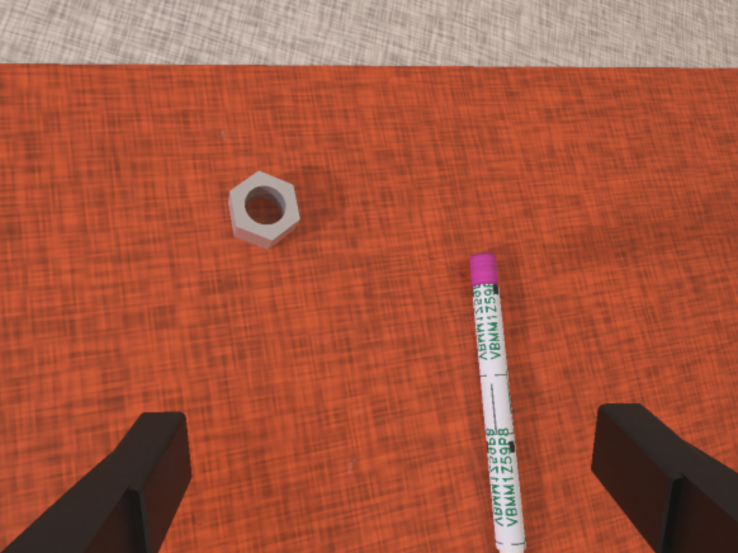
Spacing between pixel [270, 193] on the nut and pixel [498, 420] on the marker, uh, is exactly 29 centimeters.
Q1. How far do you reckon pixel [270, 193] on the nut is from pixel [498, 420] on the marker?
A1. 29 centimeters

